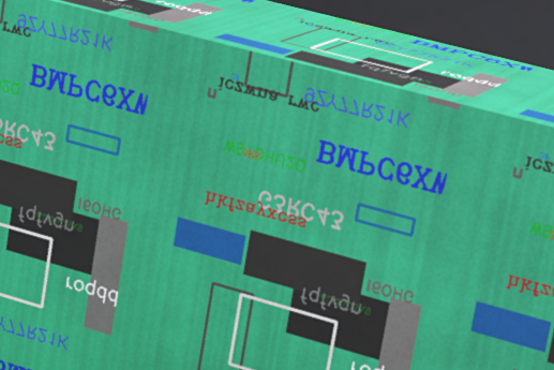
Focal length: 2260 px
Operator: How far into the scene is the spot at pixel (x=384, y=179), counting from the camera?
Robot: 55.9 centimetres
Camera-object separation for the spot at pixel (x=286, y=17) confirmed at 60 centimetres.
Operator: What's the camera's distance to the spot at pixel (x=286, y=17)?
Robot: 60 centimetres
